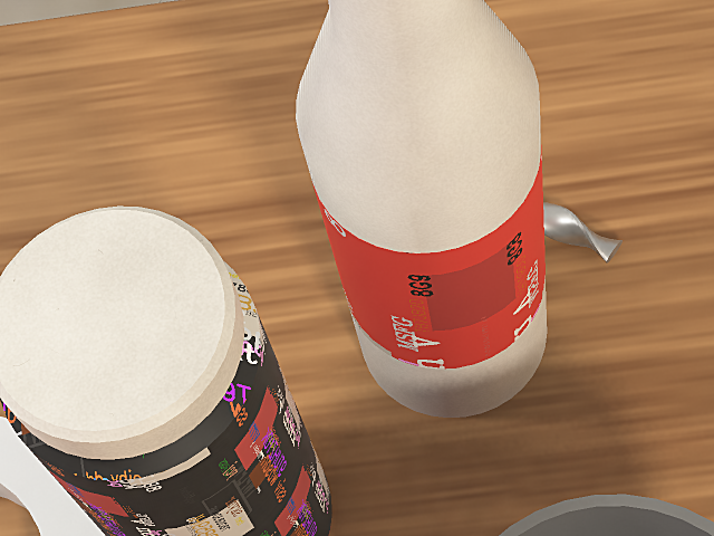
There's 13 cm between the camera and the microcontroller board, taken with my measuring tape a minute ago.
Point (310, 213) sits 54.2 cm from the camera.
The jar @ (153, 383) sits 35.2 cm from the camera.
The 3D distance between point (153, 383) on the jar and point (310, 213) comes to 19.7 cm.
